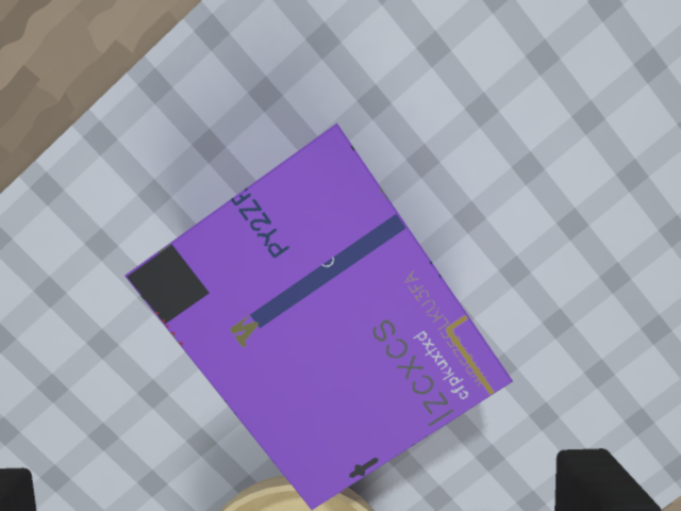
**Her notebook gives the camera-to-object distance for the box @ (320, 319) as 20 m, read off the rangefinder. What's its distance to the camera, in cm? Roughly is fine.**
I think there's been a mix-up: it looks like 20 cm, not 20 m.

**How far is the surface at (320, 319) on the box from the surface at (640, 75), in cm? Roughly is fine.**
Roughly 19 cm

